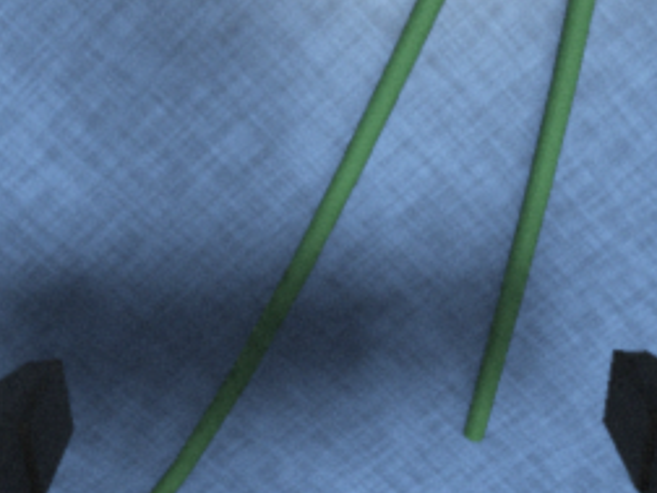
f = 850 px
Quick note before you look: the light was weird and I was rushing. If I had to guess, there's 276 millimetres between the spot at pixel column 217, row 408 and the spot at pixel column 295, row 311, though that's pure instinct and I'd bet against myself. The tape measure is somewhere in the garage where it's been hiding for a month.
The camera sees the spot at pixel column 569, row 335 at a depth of 242 millimetres.
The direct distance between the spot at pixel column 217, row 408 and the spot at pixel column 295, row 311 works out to 36 millimetres.
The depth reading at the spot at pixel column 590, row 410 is 253 millimetres.
